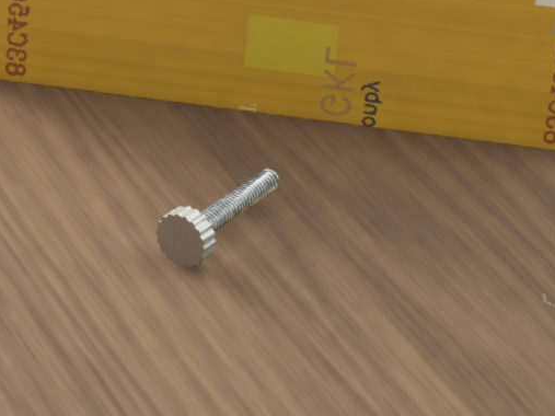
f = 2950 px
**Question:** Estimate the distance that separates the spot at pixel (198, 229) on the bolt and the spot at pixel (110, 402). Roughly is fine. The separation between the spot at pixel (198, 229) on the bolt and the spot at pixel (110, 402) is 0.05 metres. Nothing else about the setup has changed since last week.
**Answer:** 0.05 metres

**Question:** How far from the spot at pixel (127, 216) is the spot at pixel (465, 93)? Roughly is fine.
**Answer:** 0.08 metres

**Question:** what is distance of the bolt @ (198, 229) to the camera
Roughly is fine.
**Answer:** 0.58 metres

